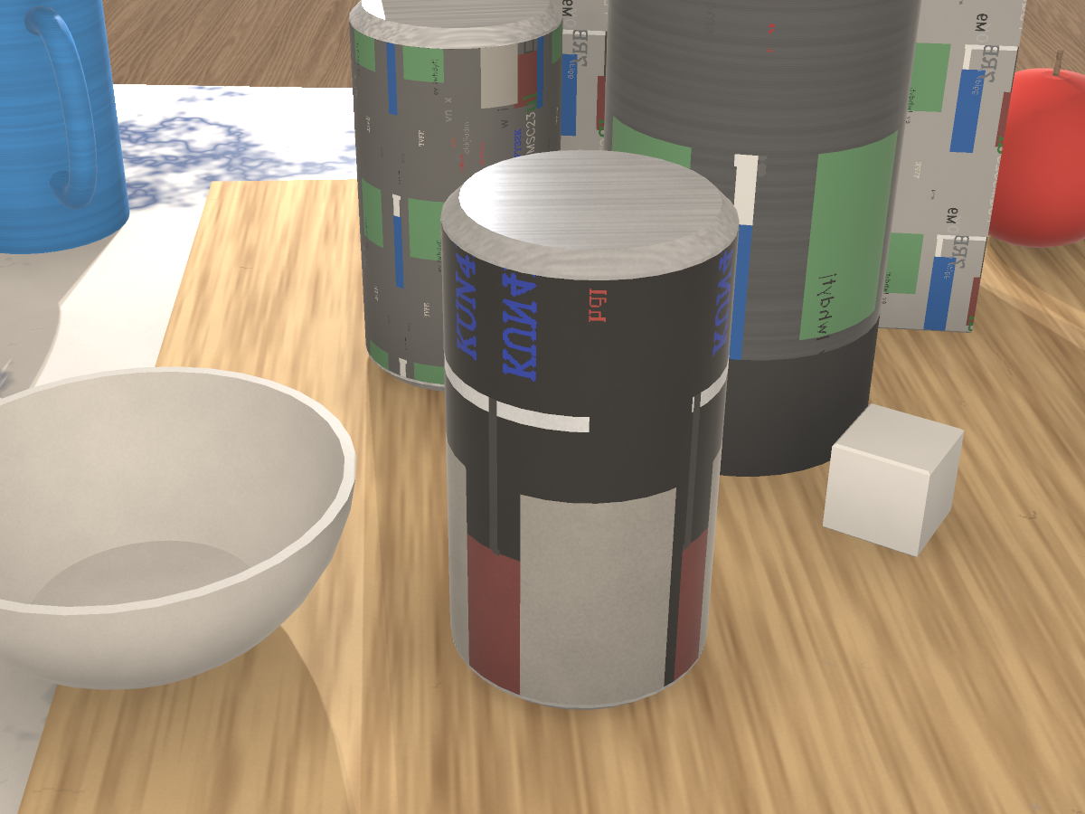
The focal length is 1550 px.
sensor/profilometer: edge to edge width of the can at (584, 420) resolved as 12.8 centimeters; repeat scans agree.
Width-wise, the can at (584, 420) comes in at 12.8 centimeters.
